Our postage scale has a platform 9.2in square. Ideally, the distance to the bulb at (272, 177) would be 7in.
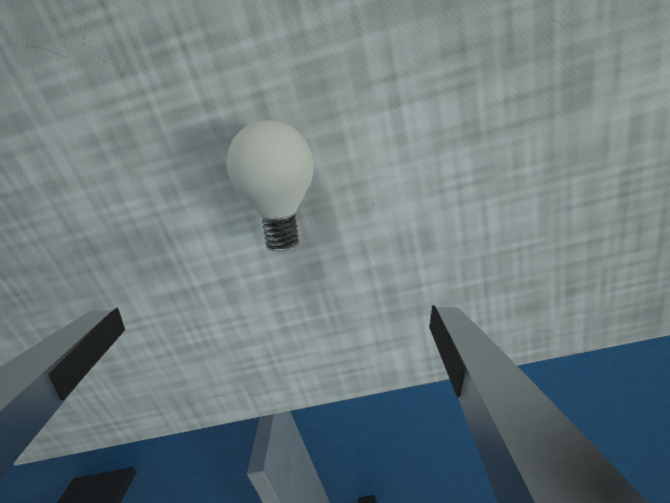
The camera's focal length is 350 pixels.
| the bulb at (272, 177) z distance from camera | 5.7in |
